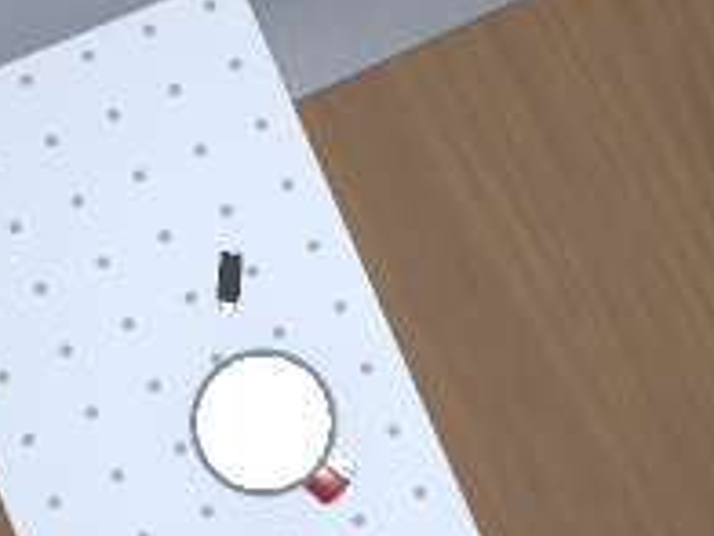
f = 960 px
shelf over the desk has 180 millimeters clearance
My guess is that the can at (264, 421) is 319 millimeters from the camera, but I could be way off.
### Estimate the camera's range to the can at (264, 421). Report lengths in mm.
Close to 421 mm.

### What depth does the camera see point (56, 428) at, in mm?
Around 531 mm.

